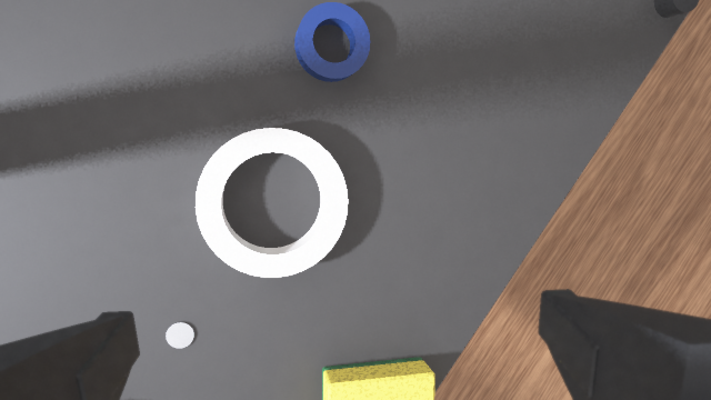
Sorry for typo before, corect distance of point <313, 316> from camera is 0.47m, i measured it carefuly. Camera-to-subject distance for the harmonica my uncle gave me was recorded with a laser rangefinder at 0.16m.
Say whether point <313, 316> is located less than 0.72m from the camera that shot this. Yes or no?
yes

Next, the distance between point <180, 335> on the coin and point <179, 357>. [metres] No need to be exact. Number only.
0.02

